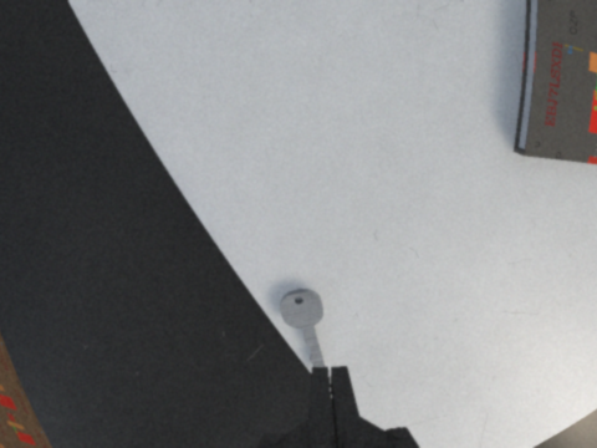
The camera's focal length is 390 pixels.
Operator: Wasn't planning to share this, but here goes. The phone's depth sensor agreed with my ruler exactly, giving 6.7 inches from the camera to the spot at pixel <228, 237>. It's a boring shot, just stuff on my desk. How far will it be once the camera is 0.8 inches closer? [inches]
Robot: 5.9 inches
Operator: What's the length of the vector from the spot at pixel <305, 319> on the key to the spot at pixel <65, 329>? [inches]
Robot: ~5.3 inches
